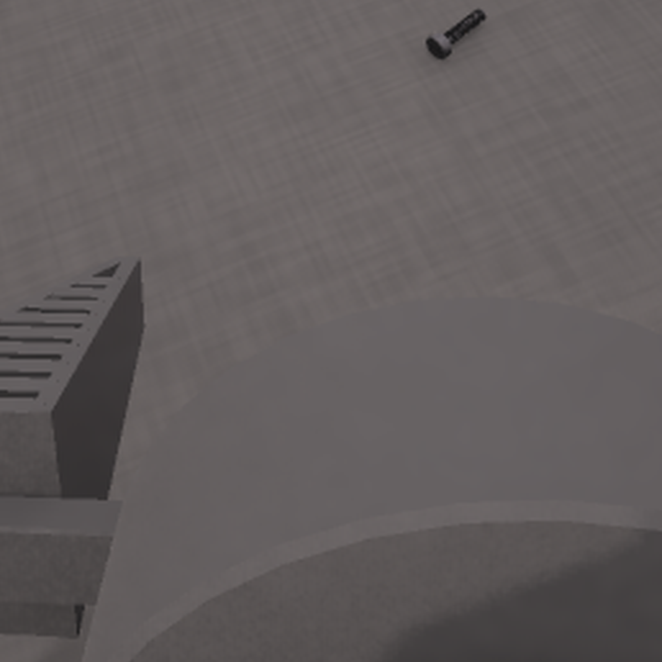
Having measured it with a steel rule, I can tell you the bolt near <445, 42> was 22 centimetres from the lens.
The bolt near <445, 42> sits 22 centimetres from the camera.
